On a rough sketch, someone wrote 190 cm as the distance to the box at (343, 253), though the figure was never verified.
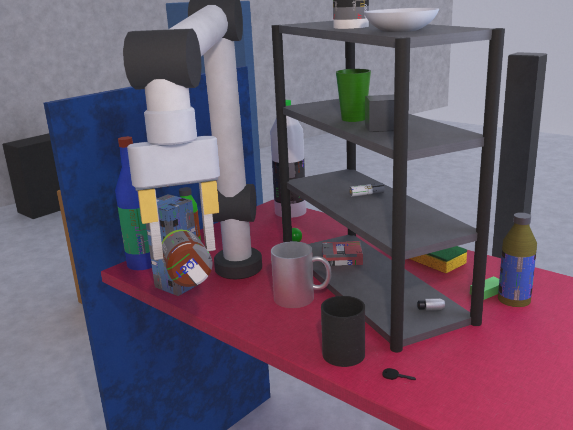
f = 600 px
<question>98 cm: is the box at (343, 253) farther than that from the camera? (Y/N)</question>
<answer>Y</answer>
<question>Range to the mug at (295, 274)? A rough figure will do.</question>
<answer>117 cm</answer>
